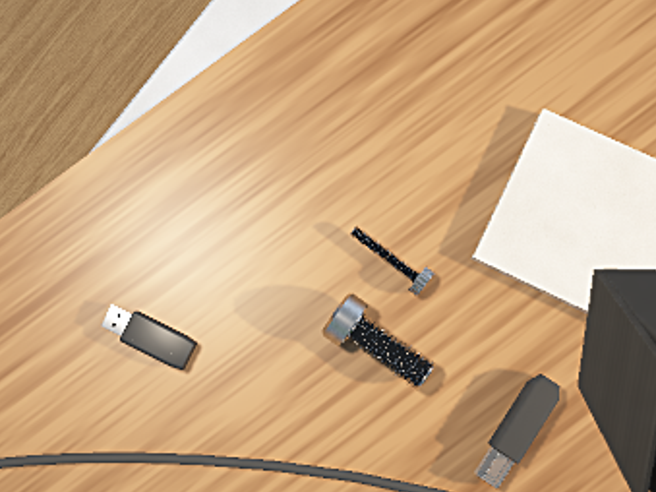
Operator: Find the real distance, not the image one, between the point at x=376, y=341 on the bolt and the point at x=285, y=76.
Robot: 14 centimeters
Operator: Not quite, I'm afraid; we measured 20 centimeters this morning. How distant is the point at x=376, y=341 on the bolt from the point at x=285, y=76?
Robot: 20 centimeters
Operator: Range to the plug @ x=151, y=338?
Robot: 57 centimeters
